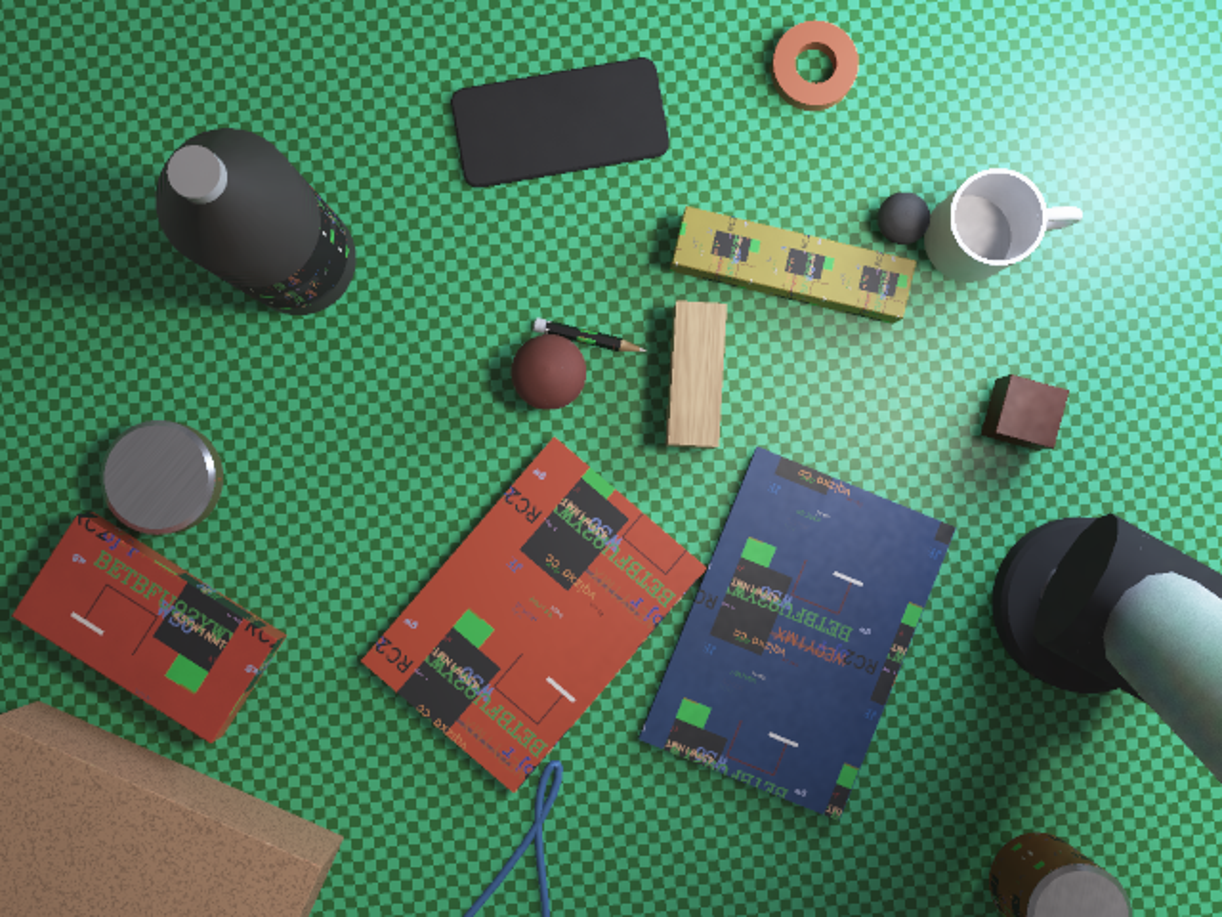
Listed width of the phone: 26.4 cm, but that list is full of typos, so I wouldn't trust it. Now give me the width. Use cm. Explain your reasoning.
Depth ≈ 117.5 cm
Edges: (551, 72), (568, 172)
Span in pixels = √((568 − 551)² + (172 − 72)²) = 101 px
Focal length ≈ 1540 px
Physical span = depth × span in pixels ÷ focal length = 117.5 × 101 ÷ 1540 = 7.7 cm
